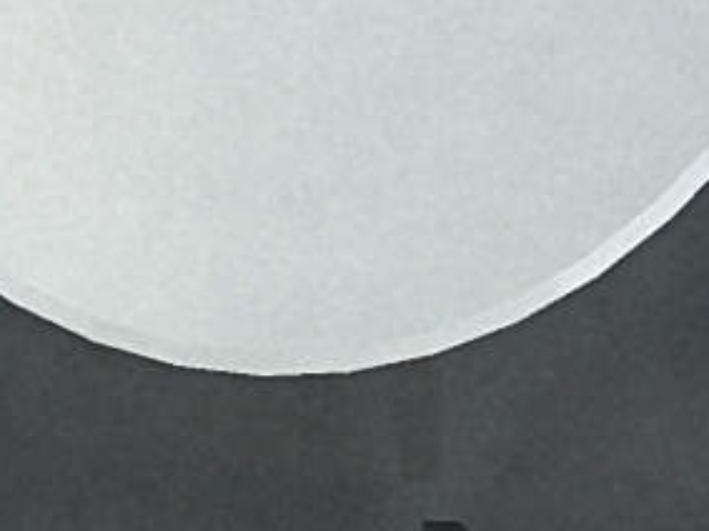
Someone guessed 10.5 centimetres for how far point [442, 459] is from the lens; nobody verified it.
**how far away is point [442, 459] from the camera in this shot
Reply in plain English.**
15.2 centimetres from the camera.

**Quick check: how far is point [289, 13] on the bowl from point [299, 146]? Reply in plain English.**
I'd say 1.9 centimetres.

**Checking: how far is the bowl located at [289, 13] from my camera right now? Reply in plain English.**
Somewhere near 12.5 centimetres.

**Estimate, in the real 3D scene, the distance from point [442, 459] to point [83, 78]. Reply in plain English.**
Looks like 8.9 centimetres.

